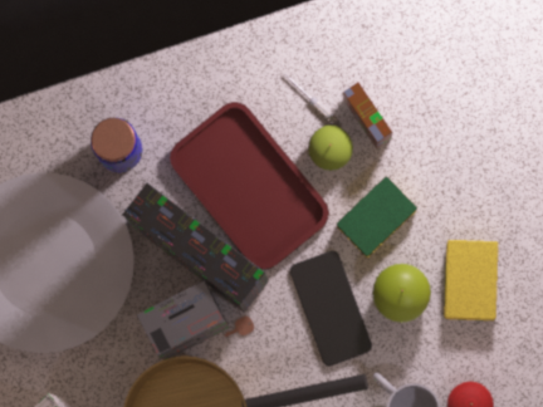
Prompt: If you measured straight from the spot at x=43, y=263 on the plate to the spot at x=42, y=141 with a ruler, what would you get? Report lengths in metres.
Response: 0.17 m

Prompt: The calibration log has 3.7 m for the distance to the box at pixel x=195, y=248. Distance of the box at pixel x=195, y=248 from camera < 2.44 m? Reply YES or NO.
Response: NO

